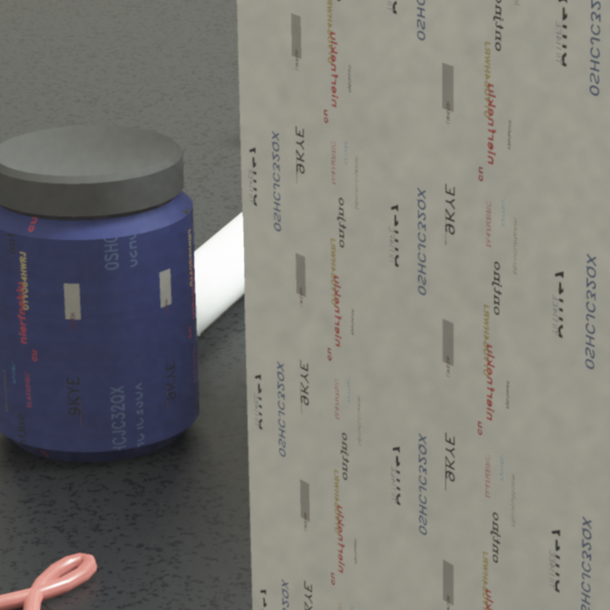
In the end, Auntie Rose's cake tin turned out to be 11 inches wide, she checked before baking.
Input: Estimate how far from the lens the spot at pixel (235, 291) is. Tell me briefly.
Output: Maybe 41 inches.
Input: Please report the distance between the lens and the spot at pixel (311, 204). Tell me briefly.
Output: Depth: 26 inches.
